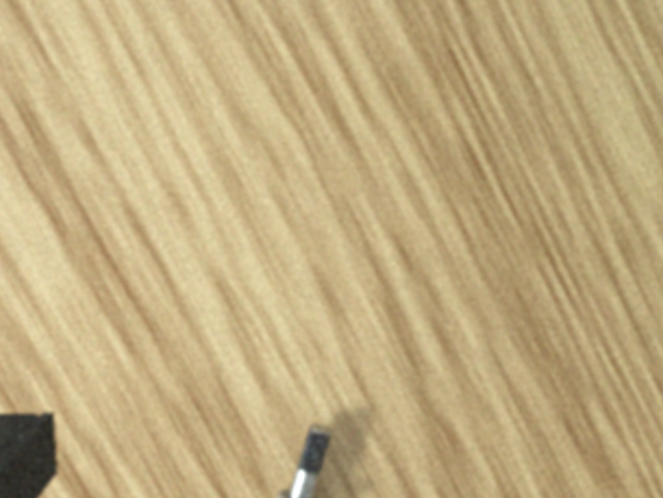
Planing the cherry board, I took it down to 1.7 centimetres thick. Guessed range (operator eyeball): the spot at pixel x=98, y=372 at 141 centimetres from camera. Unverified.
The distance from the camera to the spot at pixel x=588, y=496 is 32 centimetres.
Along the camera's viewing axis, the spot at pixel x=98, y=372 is 32 centimetres out.
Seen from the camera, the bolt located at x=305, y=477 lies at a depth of 32 centimetres.
